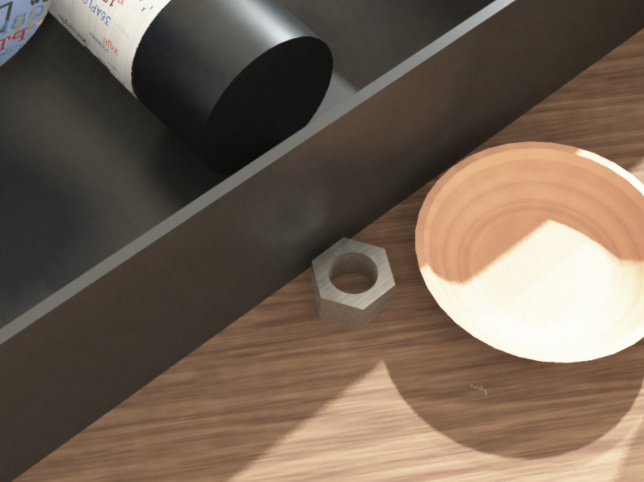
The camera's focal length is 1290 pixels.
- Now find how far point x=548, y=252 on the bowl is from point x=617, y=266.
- 24 millimetres
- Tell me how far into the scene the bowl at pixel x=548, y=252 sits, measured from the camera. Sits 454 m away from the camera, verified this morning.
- About 454 millimetres, going by the photo. Is 454 m a typo?
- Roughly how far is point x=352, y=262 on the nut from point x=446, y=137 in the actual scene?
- 57 millimetres
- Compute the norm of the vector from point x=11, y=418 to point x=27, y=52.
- 178 millimetres
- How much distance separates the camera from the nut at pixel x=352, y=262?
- 447 millimetres
